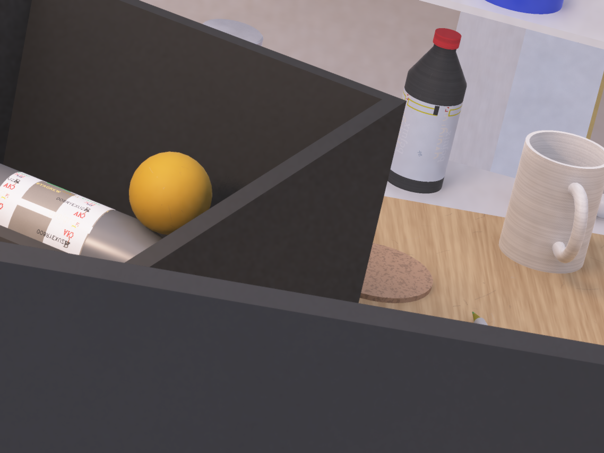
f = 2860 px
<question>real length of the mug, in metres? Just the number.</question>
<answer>0.11</answer>
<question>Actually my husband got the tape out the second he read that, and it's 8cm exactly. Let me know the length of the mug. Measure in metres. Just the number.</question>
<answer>0.08</answer>
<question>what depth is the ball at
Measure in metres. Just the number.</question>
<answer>1.39</answer>
